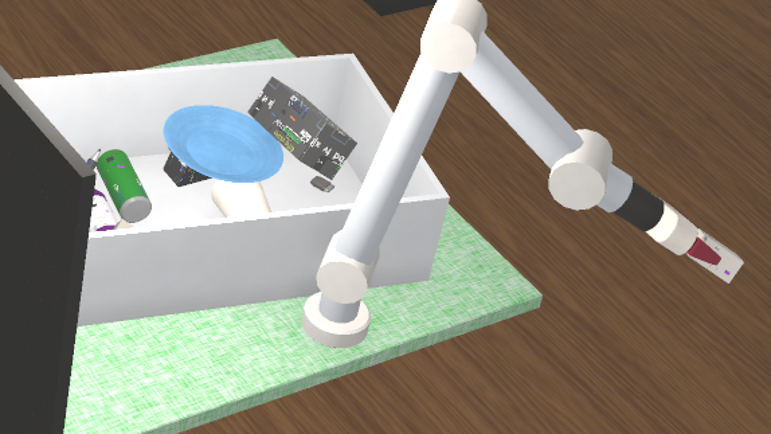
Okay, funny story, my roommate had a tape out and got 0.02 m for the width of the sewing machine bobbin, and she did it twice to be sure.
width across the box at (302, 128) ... 0.08 m
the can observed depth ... 3.31 m
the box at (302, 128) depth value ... 3.25 m
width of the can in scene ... 0.05 m
